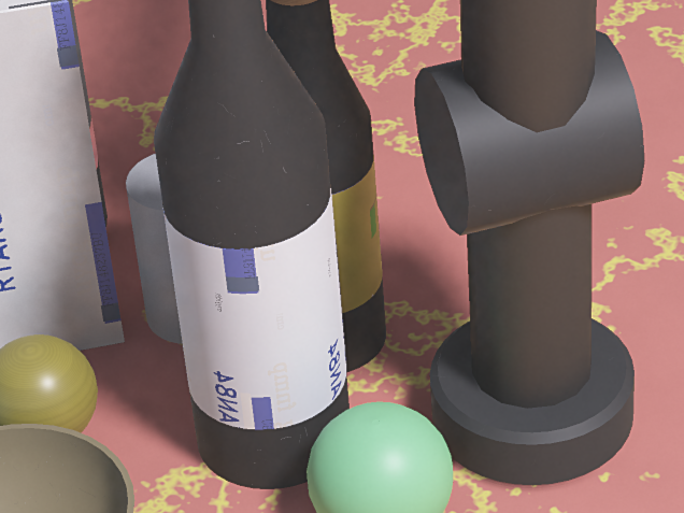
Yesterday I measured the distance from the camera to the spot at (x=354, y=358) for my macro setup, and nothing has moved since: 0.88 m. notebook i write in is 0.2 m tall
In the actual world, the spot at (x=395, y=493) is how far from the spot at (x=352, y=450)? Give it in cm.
2 cm
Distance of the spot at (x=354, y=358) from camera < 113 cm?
Yes
